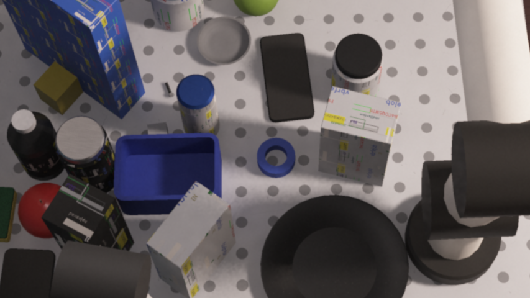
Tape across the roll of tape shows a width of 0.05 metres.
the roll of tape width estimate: 0.05 metres
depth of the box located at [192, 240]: 1.42 metres
